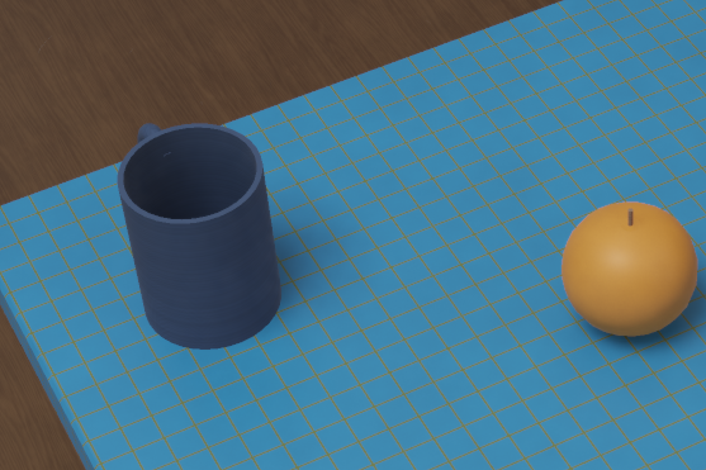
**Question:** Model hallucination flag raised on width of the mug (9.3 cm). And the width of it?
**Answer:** Around 6.9 cm

